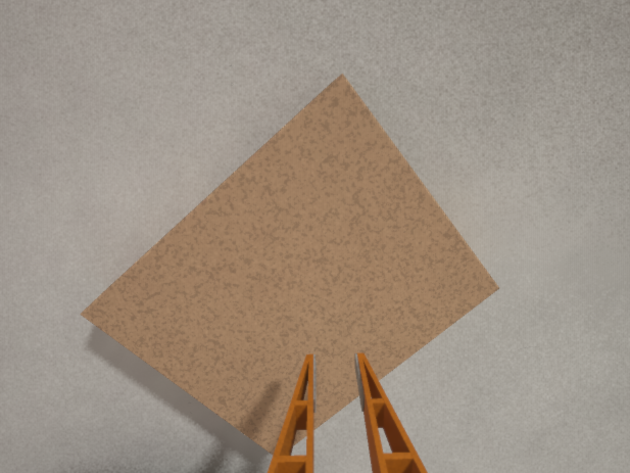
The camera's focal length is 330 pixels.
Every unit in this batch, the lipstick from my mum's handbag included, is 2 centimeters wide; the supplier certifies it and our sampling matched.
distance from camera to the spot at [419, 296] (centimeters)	14
